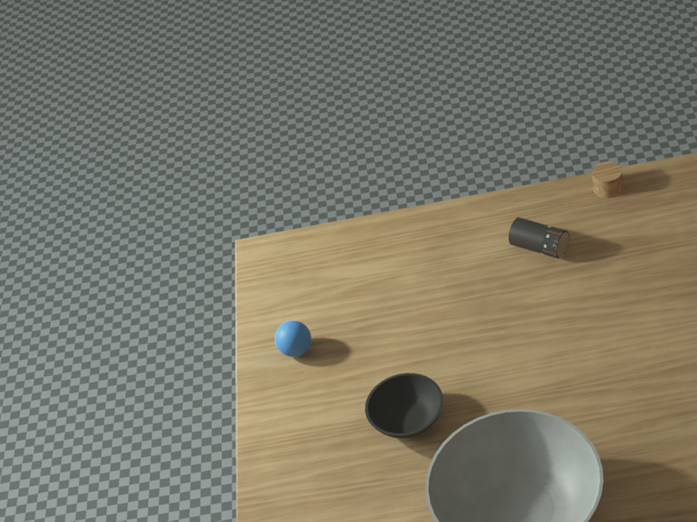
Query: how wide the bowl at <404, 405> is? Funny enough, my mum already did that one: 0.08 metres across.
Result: From what you told me, 0.08 metres.
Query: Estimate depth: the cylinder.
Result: That's 1.55 metres.
